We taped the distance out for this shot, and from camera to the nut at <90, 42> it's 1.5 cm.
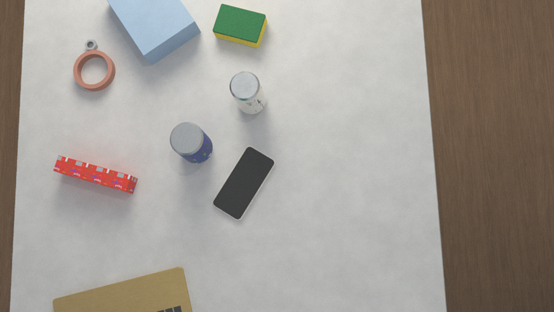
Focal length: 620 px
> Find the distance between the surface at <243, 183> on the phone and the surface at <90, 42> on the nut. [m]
0.5 m
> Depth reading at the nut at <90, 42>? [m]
It looks closer to 1.5 m, so I'd double-check that 1.5 cm.
